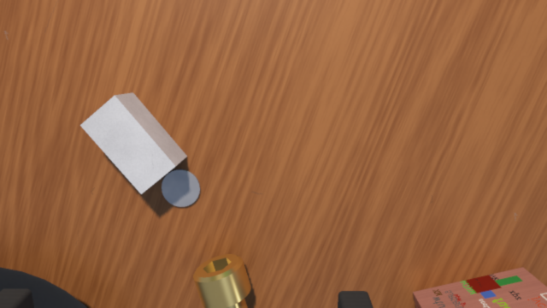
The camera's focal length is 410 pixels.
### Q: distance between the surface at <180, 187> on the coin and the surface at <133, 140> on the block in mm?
45

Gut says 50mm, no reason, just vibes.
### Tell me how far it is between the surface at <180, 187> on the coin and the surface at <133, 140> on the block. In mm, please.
45

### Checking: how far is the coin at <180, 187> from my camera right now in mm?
252

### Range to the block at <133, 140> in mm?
222

